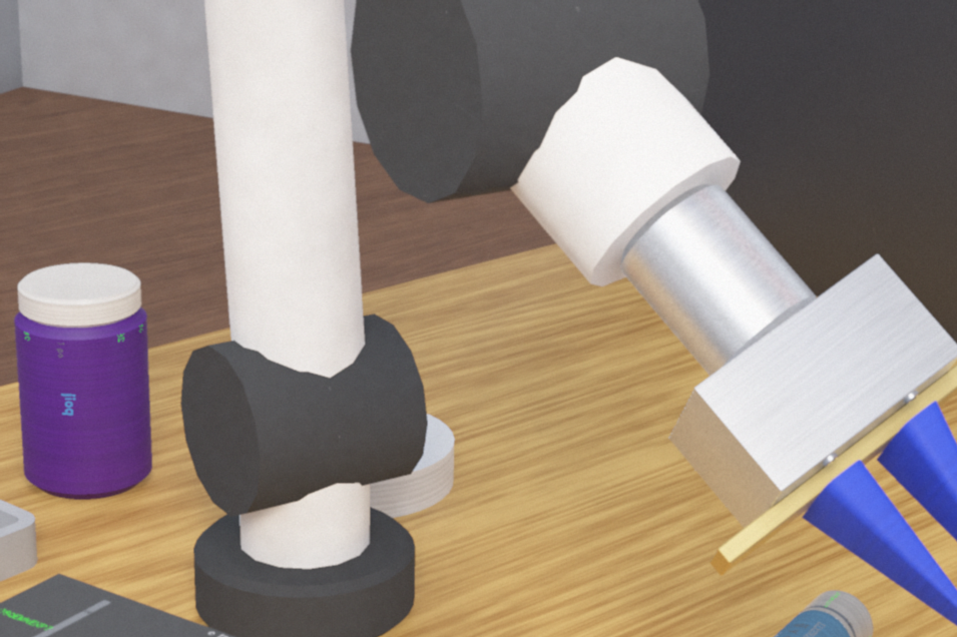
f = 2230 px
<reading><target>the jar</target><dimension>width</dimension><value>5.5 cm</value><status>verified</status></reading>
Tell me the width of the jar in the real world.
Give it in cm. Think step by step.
Real span: about 5.5 cm, as given
So the width is 5.5 cm.
